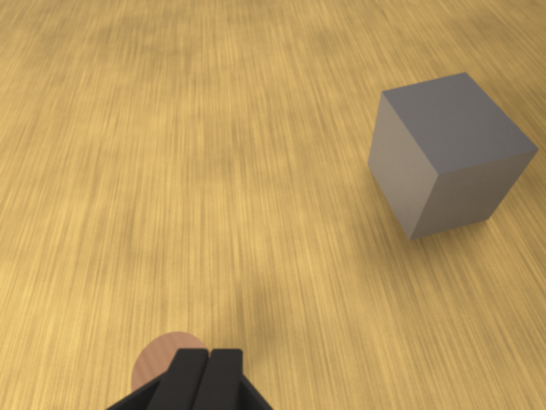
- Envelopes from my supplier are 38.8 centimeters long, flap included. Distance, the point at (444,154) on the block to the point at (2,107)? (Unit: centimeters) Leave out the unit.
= 33.9
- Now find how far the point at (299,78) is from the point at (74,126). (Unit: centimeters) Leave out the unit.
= 18.1
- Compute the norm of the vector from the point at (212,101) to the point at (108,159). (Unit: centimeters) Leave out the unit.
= 9
